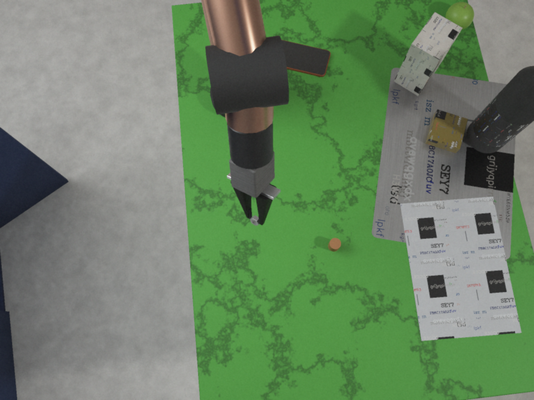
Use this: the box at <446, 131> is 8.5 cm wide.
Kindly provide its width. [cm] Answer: 8.5
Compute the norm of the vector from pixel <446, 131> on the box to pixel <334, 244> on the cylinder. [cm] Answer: 42.6
